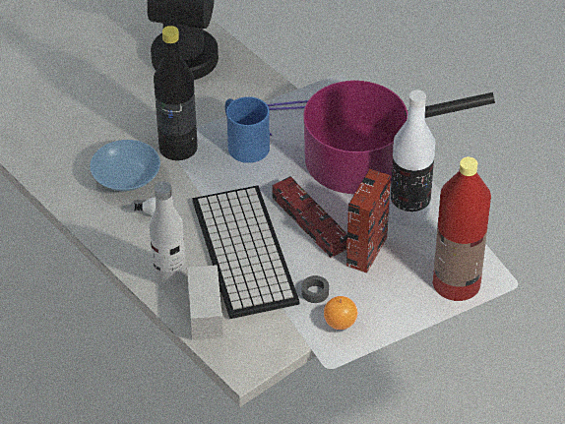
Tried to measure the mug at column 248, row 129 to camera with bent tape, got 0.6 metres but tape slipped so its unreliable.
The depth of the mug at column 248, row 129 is 3.4 metres.
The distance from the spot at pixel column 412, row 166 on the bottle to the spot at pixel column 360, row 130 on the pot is 0.3 metres.
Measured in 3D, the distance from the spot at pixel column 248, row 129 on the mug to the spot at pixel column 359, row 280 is 0.4 metres.
